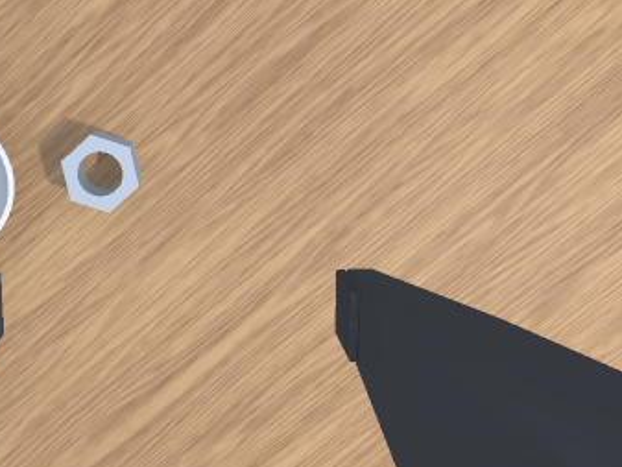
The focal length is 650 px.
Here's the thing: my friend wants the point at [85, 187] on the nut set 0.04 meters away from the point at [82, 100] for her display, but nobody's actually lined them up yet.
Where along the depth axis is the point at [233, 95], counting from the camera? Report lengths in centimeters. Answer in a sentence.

Along the camera's viewing axis, the point at [233, 95] is 36.4 centimetres out.

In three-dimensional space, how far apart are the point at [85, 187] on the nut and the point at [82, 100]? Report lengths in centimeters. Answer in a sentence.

Between the point at [85, 187] on the nut and the point at [82, 100], the distance is 5 centimetres.

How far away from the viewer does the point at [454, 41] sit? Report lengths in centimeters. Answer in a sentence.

The camera is separated from the point at [454, 41] by 37.6 centimetres.

